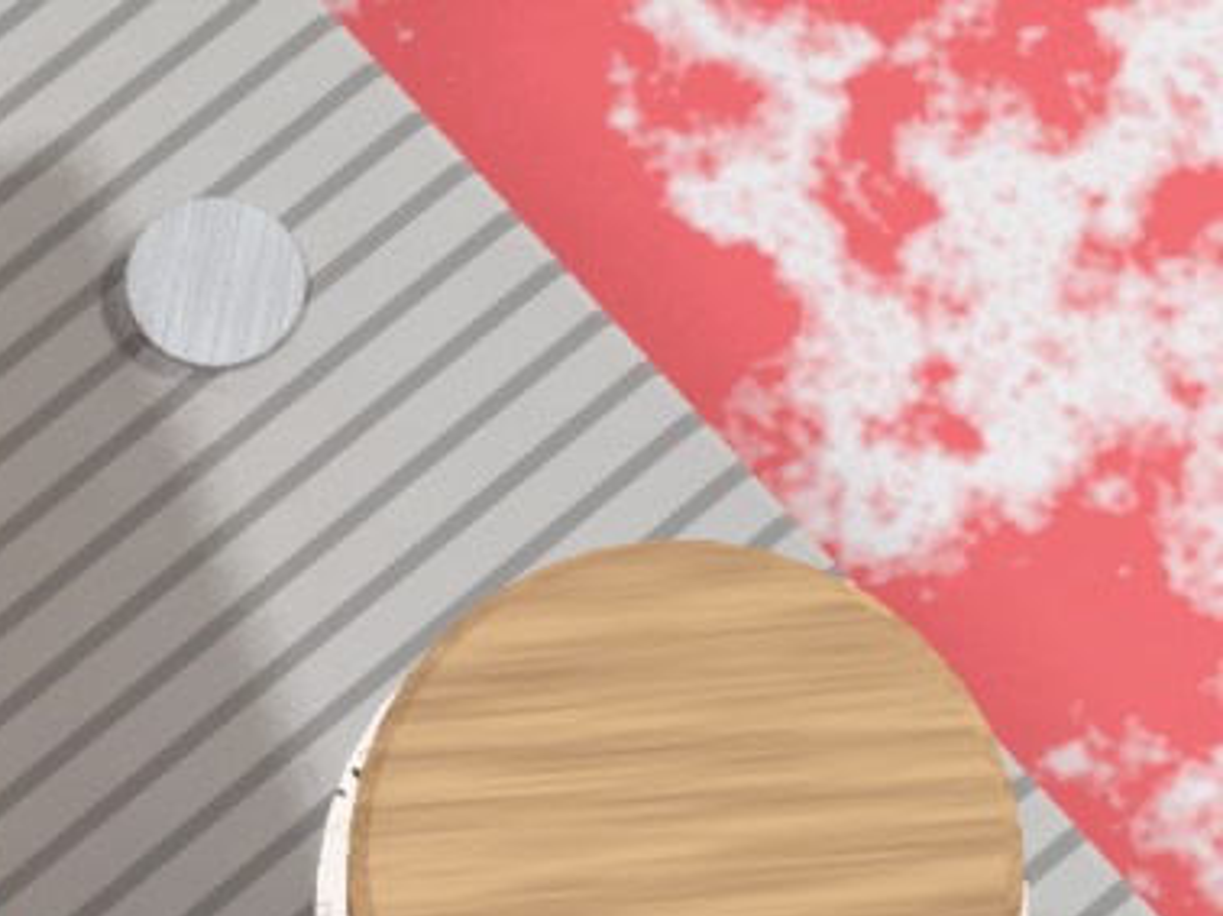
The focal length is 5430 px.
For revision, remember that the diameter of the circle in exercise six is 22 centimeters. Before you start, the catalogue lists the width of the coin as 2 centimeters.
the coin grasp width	2 centimeters
